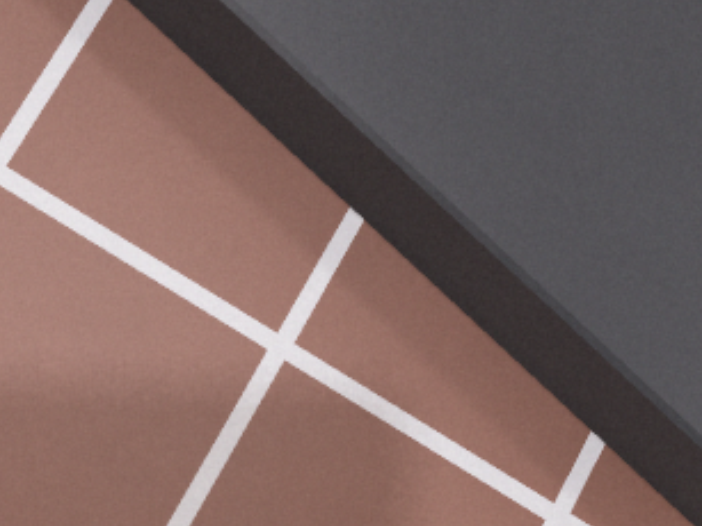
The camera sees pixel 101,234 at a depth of 7.3 in.
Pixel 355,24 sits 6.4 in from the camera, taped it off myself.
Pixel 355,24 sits 6.4 in from the camera.
